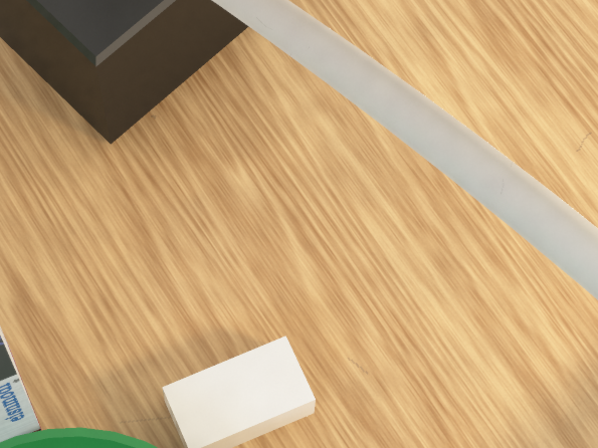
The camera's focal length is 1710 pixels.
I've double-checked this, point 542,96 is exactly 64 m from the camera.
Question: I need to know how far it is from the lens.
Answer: 64 m can't be right. It looks like about 64.5 cm.

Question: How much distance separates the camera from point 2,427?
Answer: 54.4 cm.

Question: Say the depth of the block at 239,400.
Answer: 58.1 cm.

